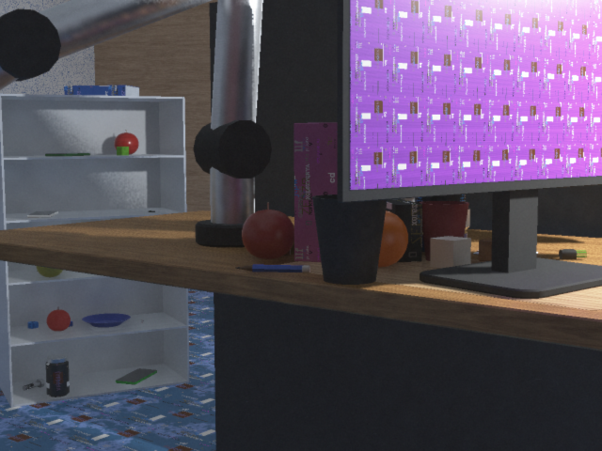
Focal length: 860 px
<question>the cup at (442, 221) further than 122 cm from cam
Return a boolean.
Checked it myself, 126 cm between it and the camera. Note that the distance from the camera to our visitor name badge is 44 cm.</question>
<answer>true</answer>
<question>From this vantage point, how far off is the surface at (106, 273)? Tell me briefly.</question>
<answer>The distance from the camera to the surface at (106, 273) is 136 cm.</answer>
